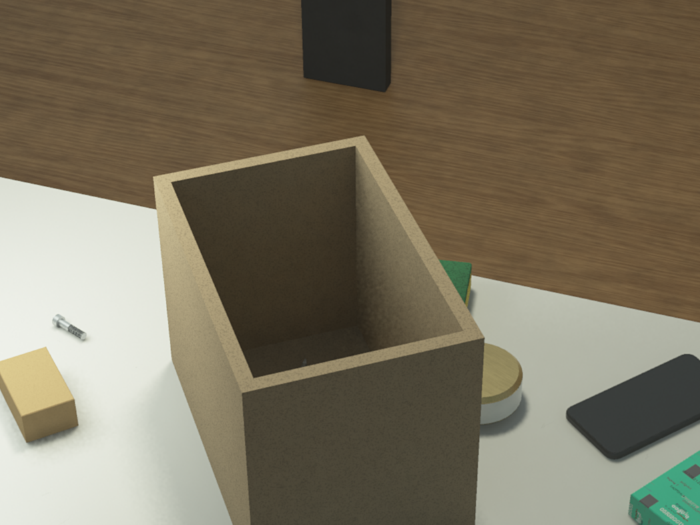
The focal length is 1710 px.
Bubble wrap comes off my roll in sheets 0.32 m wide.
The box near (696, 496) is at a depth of 1.49 m.
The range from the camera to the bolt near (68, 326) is 1.7 m.
